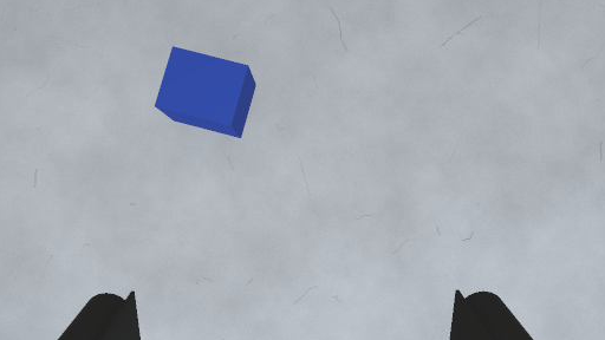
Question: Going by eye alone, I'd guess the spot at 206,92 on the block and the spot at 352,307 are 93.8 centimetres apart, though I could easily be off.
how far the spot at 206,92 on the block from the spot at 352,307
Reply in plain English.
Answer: About 13 centimetres apart.

